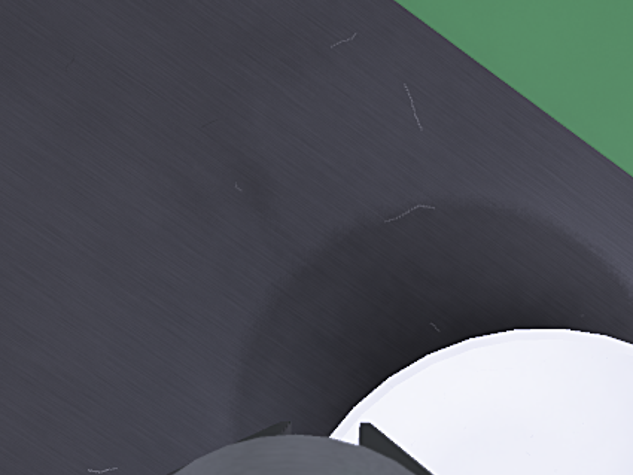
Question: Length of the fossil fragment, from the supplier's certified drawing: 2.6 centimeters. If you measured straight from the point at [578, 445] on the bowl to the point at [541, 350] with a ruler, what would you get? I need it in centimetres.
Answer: approx 4.6 centimeters

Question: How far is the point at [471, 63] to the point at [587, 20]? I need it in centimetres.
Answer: The distance is about 4.1 centimeters.

